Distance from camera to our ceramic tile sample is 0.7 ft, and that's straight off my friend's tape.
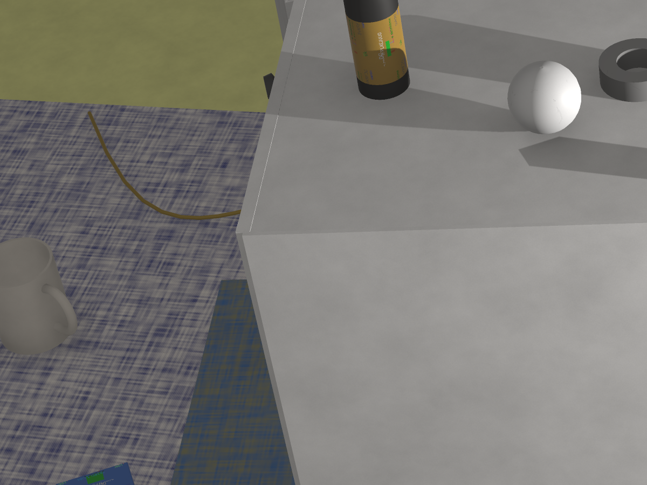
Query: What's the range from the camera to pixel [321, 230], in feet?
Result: 4.9
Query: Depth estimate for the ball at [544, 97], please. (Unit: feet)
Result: 4.9
